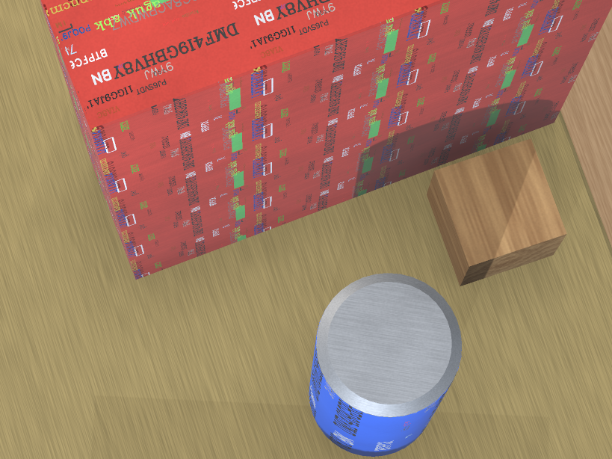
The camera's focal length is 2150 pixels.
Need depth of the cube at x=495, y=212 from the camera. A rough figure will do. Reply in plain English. The distance from the camera to the cube at x=495, y=212 is 35 inches.
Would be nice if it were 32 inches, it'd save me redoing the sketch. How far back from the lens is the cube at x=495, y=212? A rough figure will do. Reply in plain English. Measured from the camera, the cube at x=495, y=212 is 35 inches away.
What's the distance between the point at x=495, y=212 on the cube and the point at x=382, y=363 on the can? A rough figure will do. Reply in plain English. Straight-line distance, the point at x=495, y=212 on the cube to the point at x=382, y=363 on the can: 5 inches.
